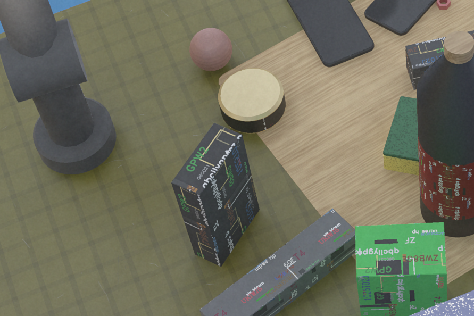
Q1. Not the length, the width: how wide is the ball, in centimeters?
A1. about 6 centimeters

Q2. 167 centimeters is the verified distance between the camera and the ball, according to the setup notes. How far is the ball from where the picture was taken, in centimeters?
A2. 167 centimeters

